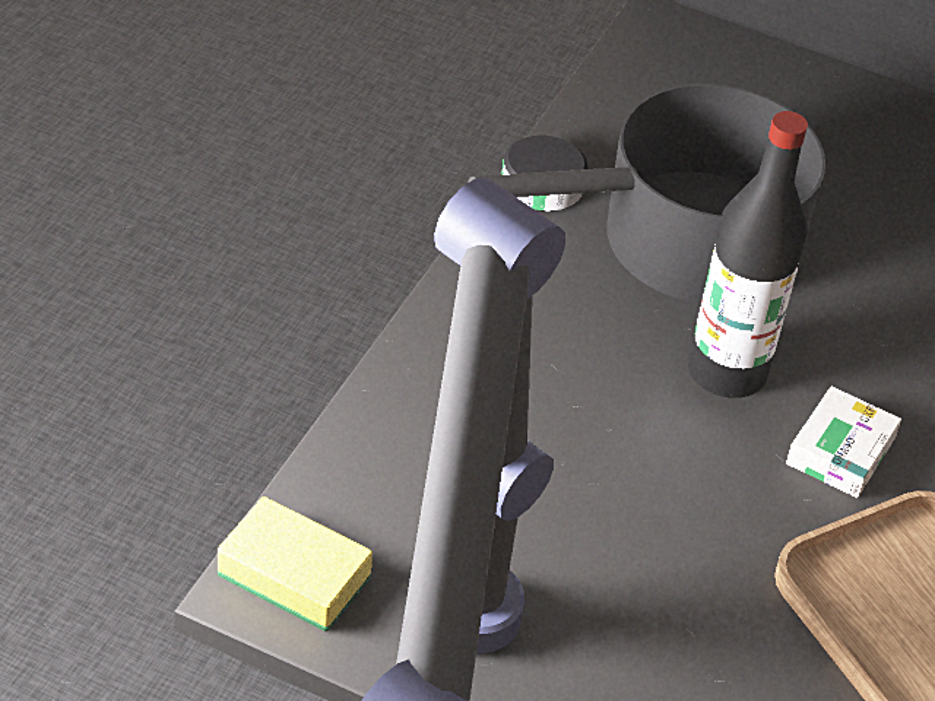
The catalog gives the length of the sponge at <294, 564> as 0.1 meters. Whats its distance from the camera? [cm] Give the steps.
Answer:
Actual size = 10.0 cm, as given
Edges: (233, 531), (355, 594)
Size in the image = sqrt((355 - 233)**2 + (594 - 531)**2) = 137 px
Focal length ~ 2200 px
Depth = focal length * actual size / size in the image = 2200 * 10.0 / 137 = 160.6 cm
